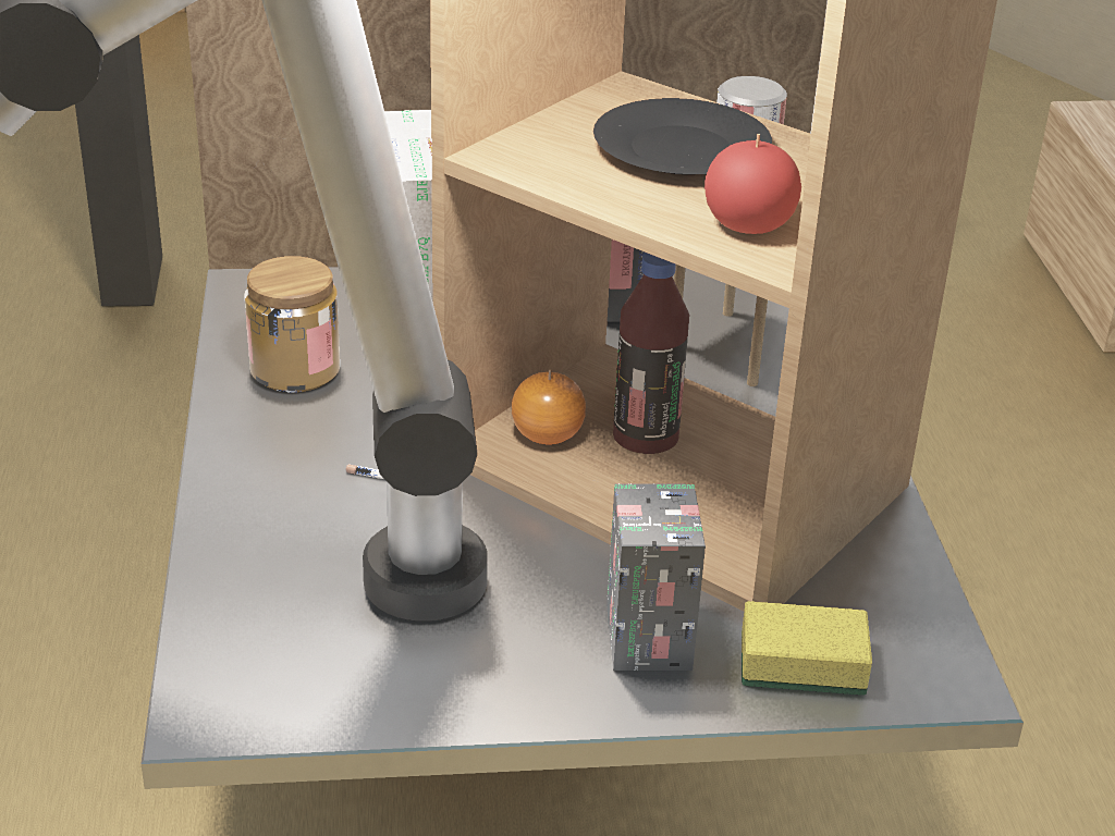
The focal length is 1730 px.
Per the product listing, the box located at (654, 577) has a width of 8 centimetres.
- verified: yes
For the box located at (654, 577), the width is 8 centimetres.
